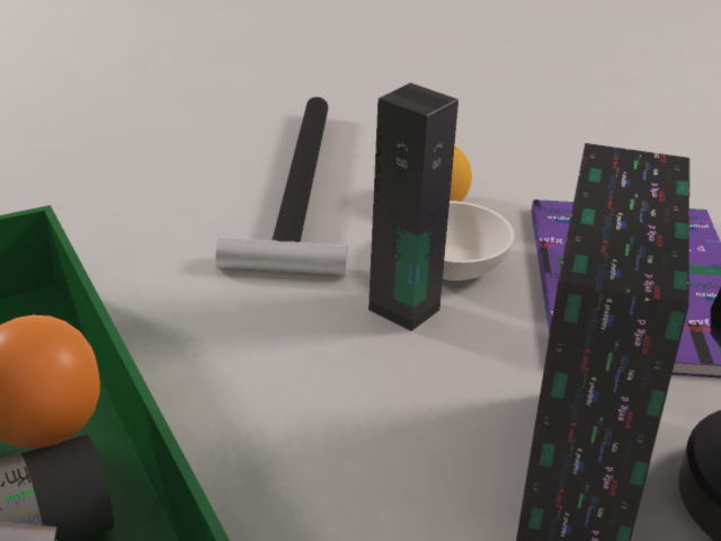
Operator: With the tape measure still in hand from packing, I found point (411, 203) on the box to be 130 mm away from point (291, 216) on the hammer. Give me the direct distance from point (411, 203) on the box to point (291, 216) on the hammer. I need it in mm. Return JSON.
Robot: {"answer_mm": 130}
